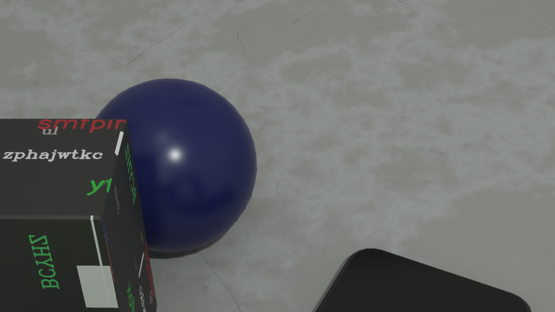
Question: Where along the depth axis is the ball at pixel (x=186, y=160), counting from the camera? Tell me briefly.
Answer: I'd estimate 13.4 inches.

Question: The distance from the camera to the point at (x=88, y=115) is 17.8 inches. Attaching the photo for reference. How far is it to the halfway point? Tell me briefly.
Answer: That would be 8.9 inches.

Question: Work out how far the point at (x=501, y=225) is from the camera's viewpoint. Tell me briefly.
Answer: Depth: 15.3 inches.

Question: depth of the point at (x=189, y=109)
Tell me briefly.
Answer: 13.6 inches from the camera.

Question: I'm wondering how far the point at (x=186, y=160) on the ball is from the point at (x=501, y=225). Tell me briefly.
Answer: Straight line: 5.3 inches.

